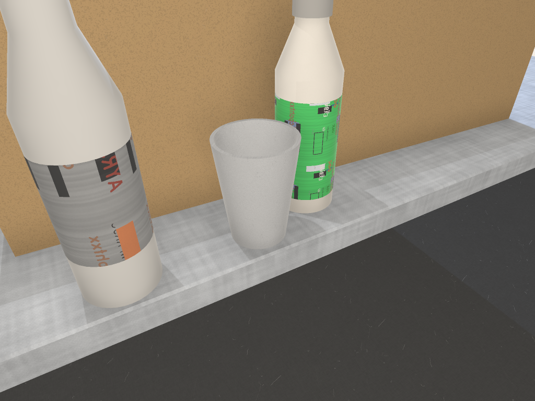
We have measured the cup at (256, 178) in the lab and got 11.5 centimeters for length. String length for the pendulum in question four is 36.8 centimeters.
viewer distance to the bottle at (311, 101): 33.1 centimeters
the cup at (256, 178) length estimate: 11.5 centimeters
